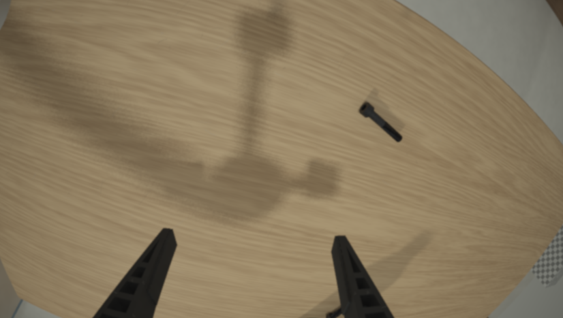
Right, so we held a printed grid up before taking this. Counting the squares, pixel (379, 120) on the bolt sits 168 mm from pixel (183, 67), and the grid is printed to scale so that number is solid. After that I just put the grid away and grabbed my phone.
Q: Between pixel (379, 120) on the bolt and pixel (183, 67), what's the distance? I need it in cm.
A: I get 16.8 cm.
